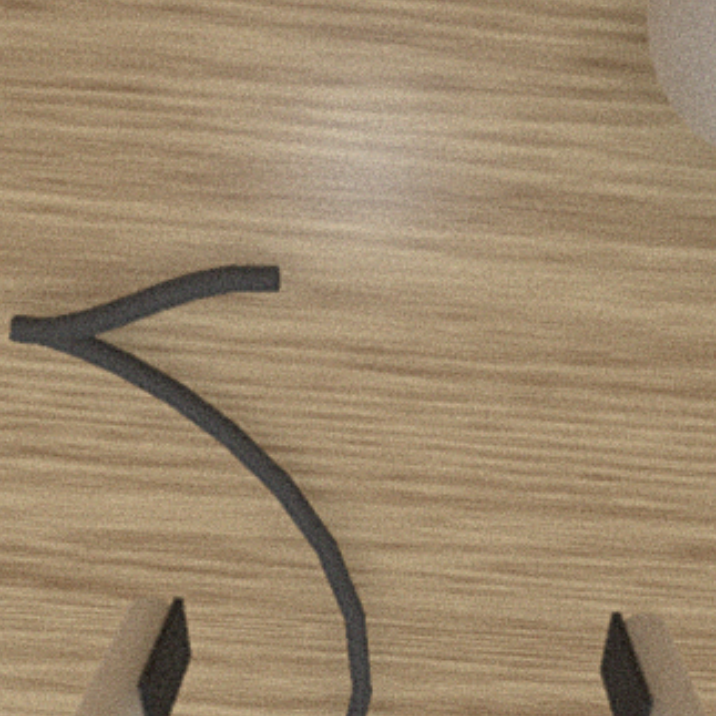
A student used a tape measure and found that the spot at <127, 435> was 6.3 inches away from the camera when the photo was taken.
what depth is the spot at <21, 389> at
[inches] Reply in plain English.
The z-distance from the camera to the spot at <21, 389> is 6.2 inches.
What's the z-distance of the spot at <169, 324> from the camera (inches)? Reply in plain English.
The camera is separated from the spot at <169, 324> by 5.9 inches.
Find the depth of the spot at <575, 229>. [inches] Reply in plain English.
The depth of the spot at <575, 229> is 5.4 inches.
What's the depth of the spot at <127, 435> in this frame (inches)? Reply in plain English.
Measured from the camera, the spot at <127, 435> is 6.3 inches away.
